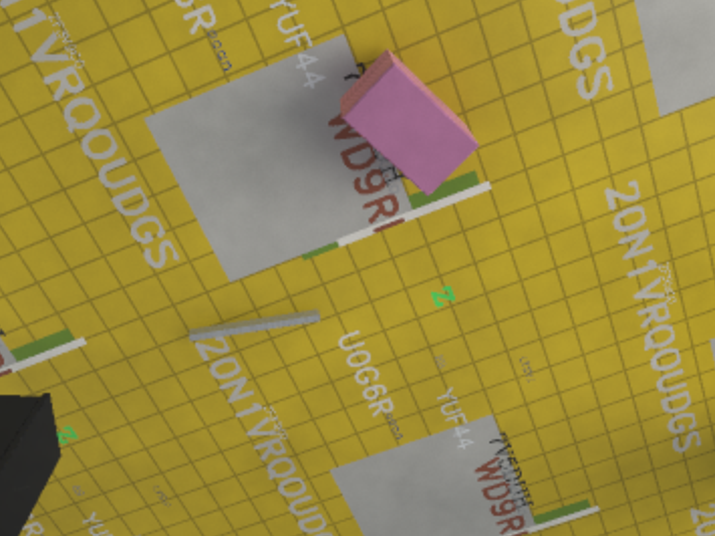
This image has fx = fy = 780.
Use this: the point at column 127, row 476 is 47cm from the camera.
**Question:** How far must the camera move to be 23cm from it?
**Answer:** 24cm

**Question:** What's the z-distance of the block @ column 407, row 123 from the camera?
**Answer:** 34.7cm

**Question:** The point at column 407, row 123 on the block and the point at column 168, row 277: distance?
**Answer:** 15.7cm

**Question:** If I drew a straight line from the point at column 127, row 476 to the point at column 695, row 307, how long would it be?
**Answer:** 34.7cm

